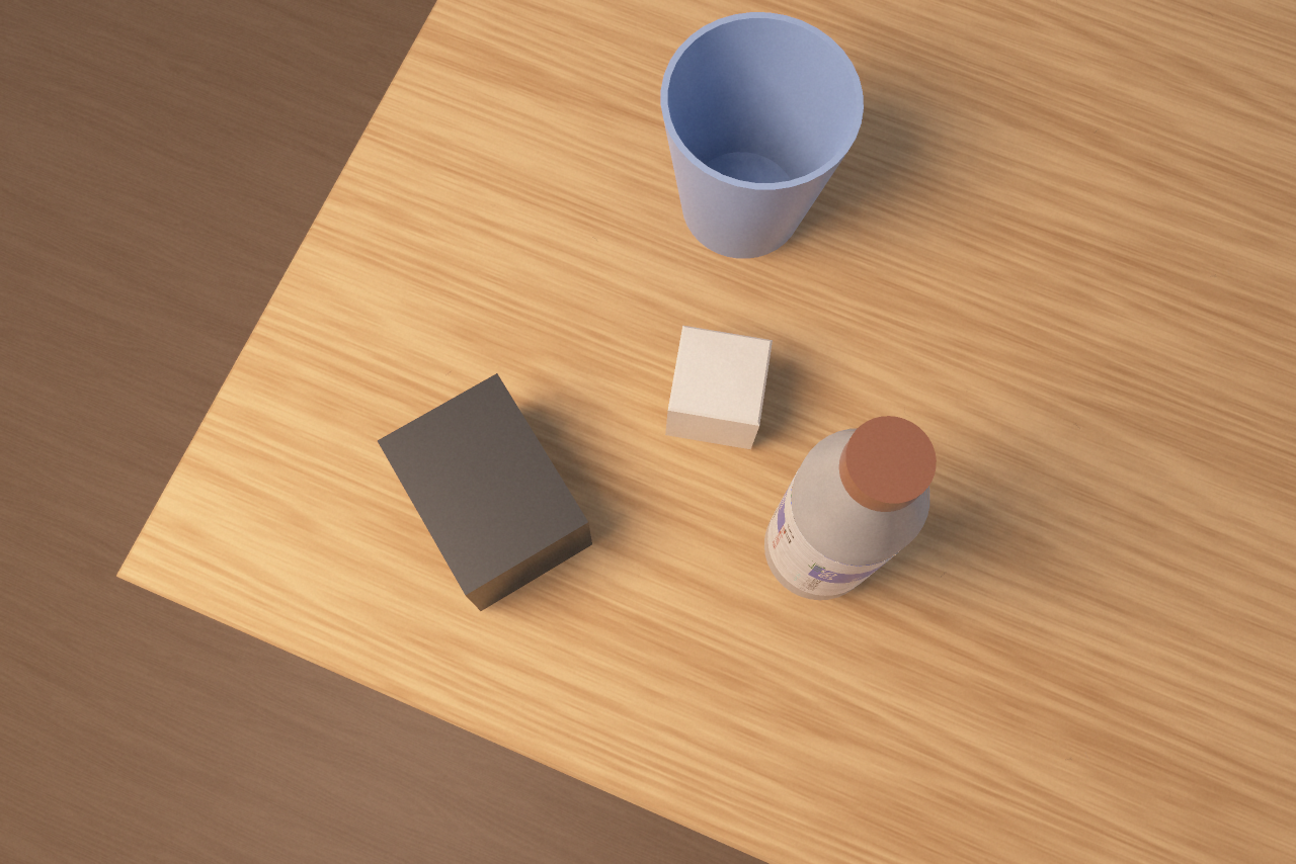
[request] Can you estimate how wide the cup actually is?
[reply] Roughly 8.4 cm.
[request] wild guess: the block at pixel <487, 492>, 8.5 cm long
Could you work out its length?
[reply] Roughly 8.6 cm.
